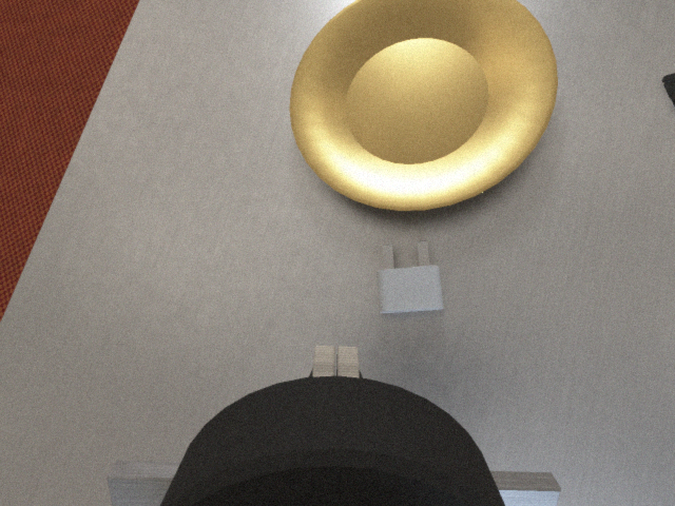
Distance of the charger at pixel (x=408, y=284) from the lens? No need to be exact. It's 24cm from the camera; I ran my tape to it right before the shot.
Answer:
Based on your figure, 24cm.
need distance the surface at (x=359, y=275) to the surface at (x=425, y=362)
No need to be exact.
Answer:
7cm
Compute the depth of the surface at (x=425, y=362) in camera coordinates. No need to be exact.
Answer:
It's 24cm away.
